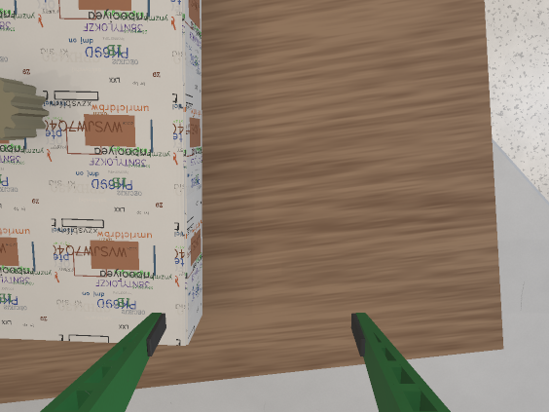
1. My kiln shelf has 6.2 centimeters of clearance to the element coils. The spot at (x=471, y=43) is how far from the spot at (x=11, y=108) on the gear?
22.1 centimeters
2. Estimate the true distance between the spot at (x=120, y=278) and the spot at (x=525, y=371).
23.7 centimeters
